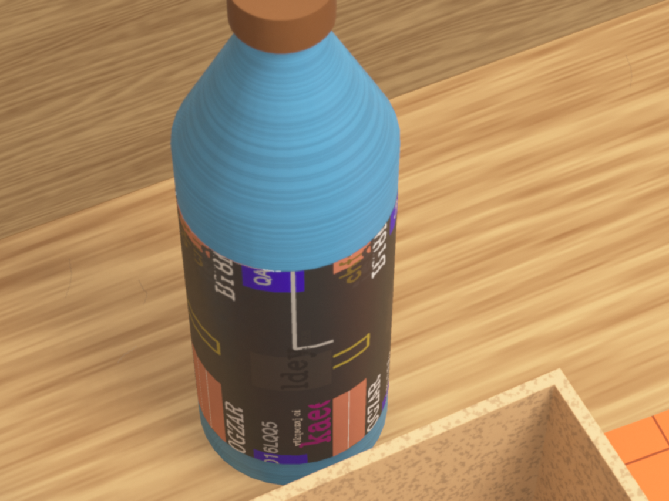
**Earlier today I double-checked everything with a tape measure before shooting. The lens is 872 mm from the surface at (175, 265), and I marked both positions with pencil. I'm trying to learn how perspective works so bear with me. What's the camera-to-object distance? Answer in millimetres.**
872 mm.

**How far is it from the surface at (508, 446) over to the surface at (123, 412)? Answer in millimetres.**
About 215 mm.

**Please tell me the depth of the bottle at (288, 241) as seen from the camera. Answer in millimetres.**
About 659 mm.

